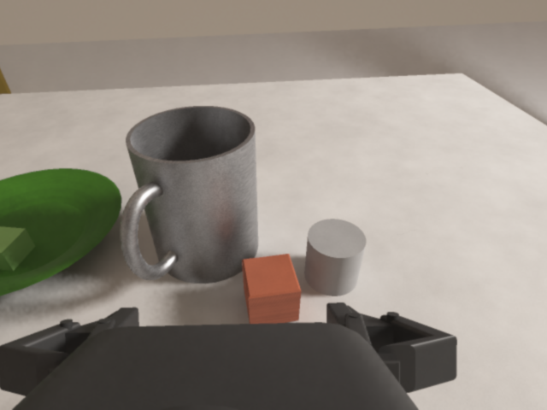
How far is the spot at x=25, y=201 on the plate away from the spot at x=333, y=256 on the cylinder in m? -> 0.305 meters
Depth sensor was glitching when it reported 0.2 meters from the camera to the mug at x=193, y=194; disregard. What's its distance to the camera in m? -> 0.214 meters
